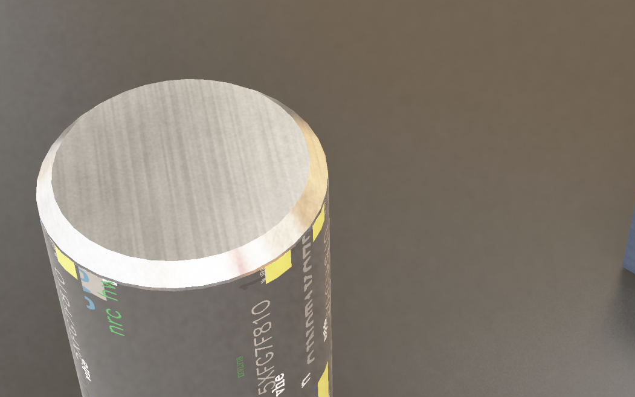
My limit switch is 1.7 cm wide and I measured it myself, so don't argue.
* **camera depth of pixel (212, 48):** 53 cm
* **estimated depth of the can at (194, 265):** 29 cm
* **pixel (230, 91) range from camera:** 33 cm
